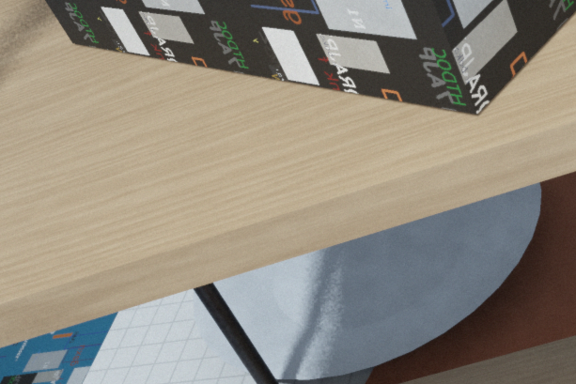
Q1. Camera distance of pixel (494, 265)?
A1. It's 56.2 cm away.

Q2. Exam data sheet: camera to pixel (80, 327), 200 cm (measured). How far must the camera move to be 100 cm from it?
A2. It works out to 100 cm.

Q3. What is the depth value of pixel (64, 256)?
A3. That's 24.7 cm.

